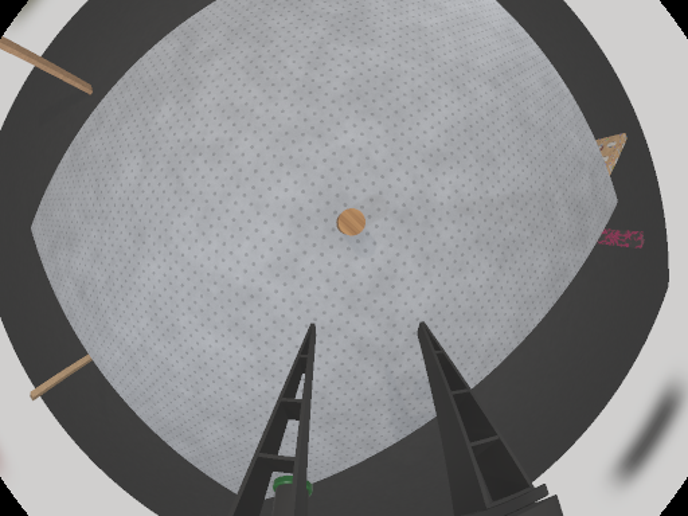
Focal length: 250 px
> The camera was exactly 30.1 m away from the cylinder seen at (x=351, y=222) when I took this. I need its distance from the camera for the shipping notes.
I think there's been a mix-up: it looks like 30.1 centimeters, not 30.1 m.
